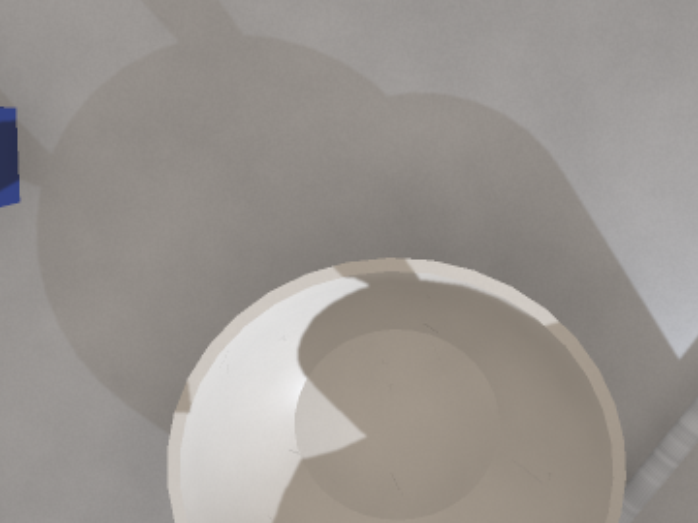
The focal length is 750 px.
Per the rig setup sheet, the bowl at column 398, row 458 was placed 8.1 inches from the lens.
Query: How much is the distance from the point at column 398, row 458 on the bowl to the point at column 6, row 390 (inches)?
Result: 4.4 inches
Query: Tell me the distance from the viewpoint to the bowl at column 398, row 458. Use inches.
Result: 8.1 inches
